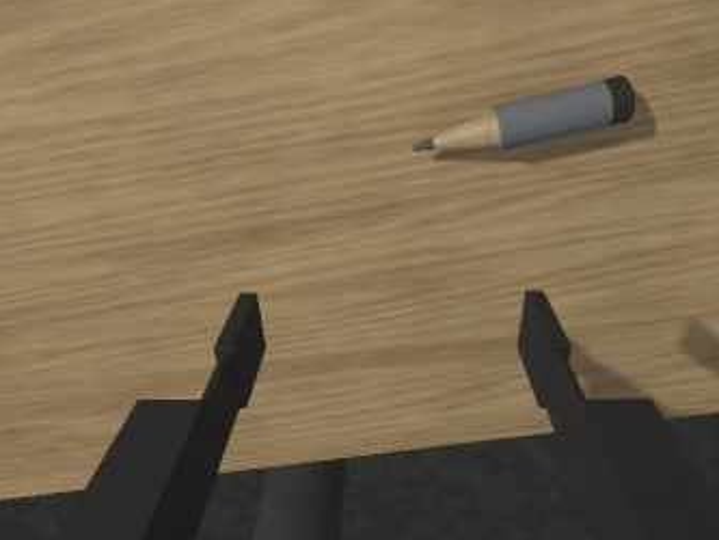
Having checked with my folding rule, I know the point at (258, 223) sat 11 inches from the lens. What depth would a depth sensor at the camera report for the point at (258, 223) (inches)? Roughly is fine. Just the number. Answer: 11
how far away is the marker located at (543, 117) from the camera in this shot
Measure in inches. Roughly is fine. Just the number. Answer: 9
